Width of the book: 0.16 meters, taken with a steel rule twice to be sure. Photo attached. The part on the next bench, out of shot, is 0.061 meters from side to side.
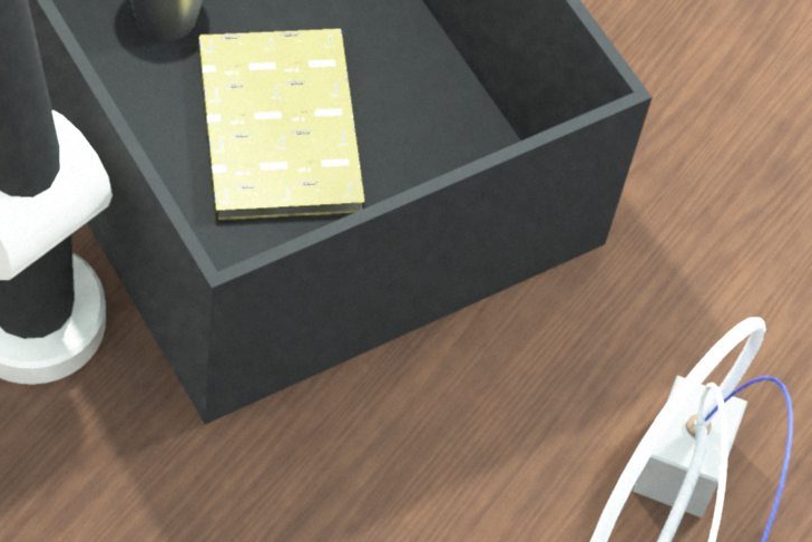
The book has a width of 0.16 meters.
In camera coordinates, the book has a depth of 2.54 meters.
